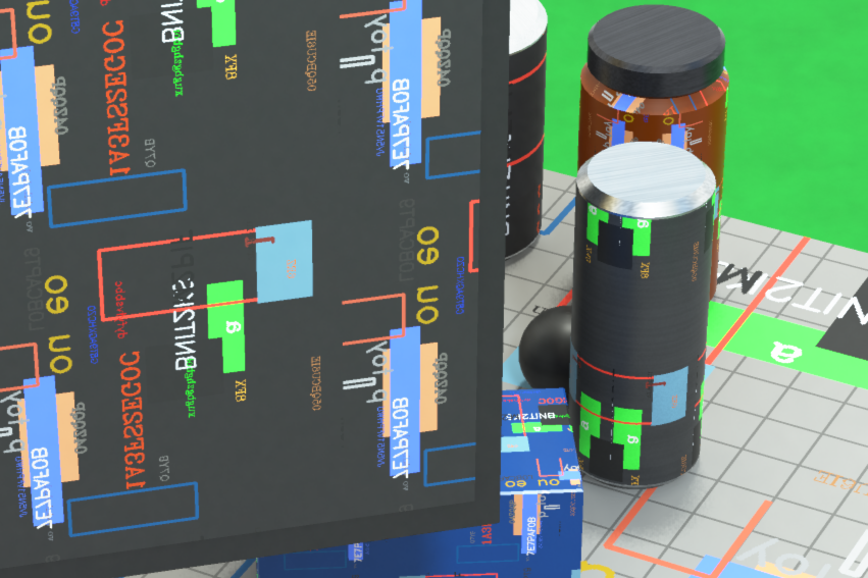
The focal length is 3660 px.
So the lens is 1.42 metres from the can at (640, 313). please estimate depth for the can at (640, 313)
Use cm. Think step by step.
Distance from the camera = 142.0 cm (your figure)
So the depth is 142.0 cm.
